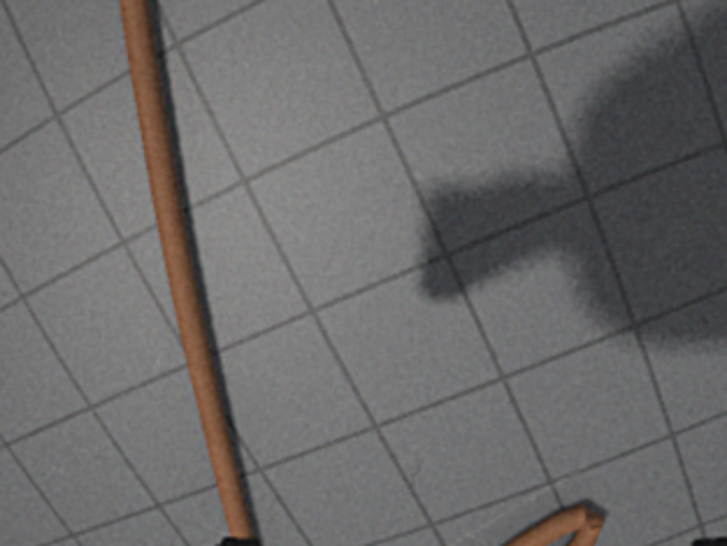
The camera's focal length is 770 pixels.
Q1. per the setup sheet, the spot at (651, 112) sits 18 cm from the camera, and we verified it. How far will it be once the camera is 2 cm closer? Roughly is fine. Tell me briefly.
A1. It works out to 16 cm.

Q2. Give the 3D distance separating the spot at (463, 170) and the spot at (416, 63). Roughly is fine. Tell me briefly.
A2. 3 cm

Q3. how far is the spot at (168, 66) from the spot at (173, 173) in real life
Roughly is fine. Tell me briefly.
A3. I get 3 cm.

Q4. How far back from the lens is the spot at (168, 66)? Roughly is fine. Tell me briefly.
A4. 19 cm.

